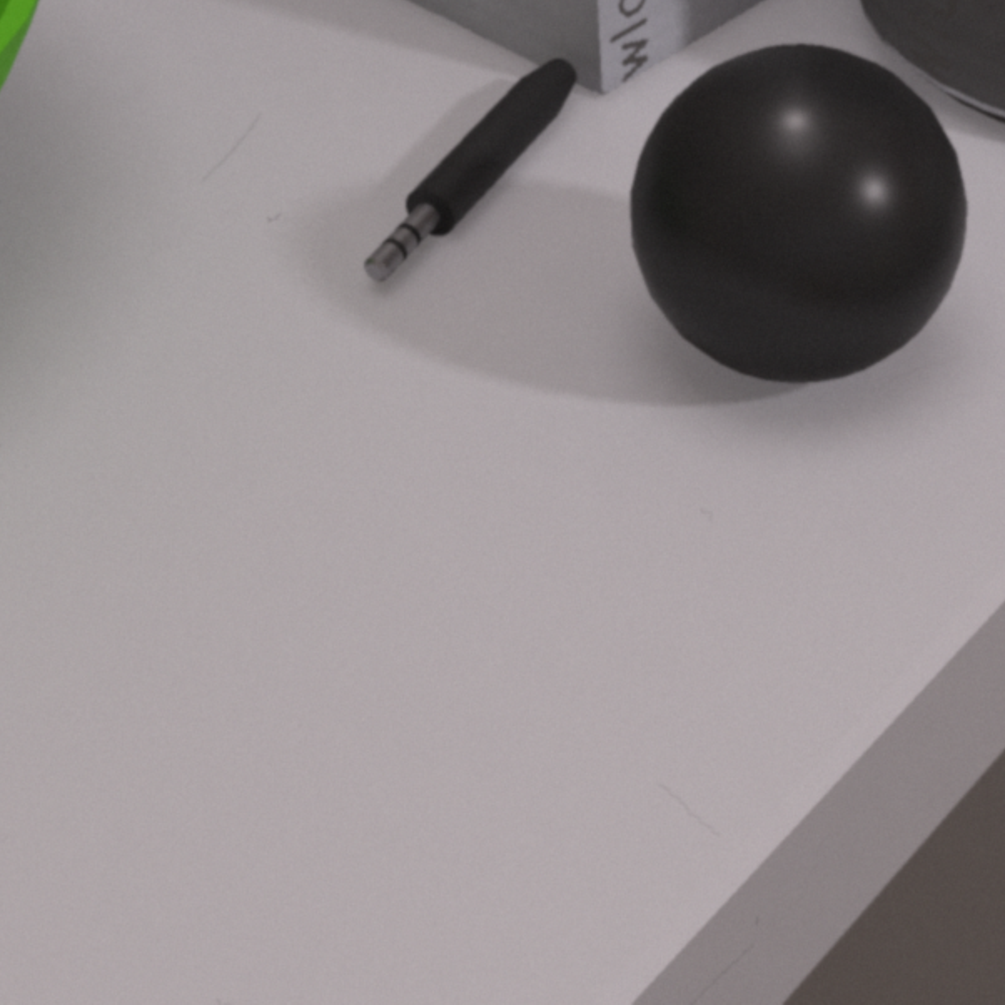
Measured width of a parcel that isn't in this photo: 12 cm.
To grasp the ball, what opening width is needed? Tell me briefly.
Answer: The width of the ball is 3.8 cm.
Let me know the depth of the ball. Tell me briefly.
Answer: The camera sees the ball at a depth of 29.5 cm.
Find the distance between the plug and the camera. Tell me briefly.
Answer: The camera is separated from the plug by 34.7 cm.
